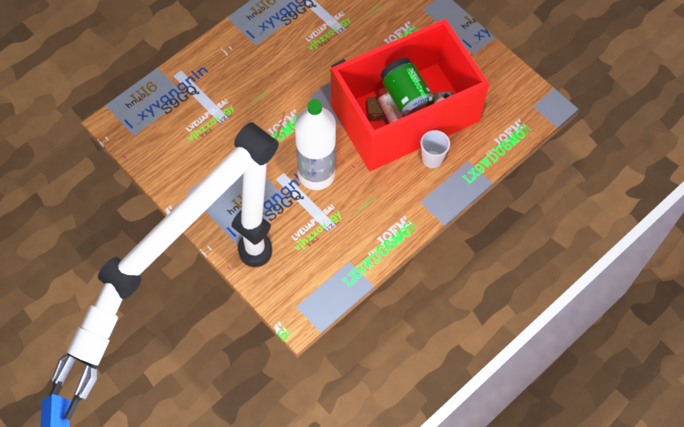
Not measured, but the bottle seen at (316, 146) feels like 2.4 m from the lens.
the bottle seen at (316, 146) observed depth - 2.27 m
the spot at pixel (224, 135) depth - 2.52 m
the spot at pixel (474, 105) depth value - 2.45 m
